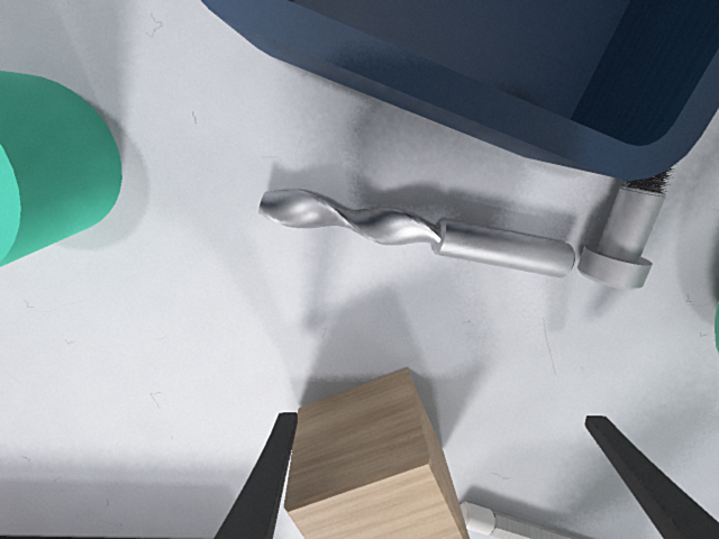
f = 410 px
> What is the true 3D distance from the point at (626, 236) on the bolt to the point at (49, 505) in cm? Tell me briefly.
Straight line: 23.2 cm.
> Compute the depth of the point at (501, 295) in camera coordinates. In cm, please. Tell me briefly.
It's 13.9 cm away.
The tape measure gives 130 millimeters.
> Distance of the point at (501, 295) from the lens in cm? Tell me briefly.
The answer is 13 cm.
